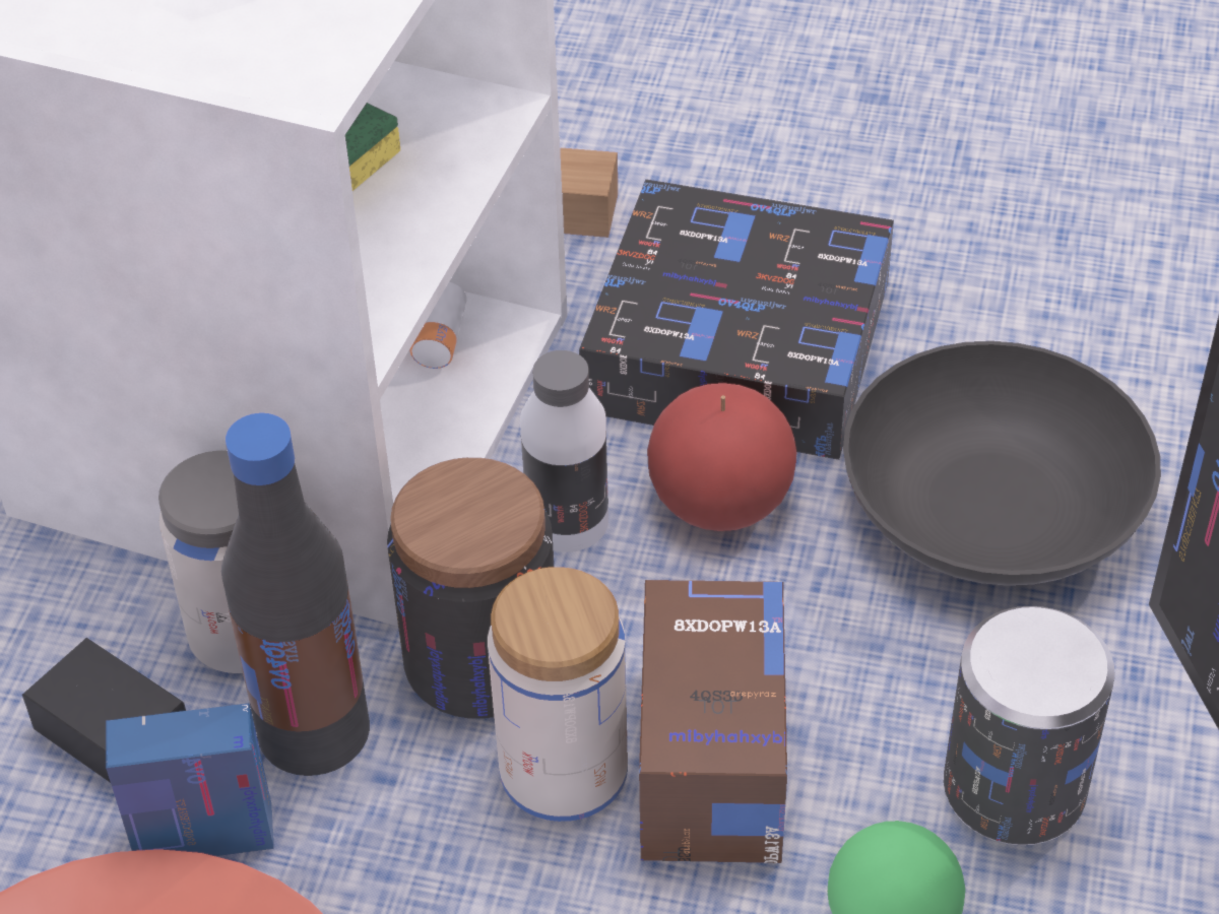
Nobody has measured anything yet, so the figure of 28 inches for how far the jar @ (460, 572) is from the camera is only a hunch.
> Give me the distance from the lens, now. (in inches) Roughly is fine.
Approx. 46 inches.
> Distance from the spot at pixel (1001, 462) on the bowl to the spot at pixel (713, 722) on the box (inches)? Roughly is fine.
Approx. 12 inches.
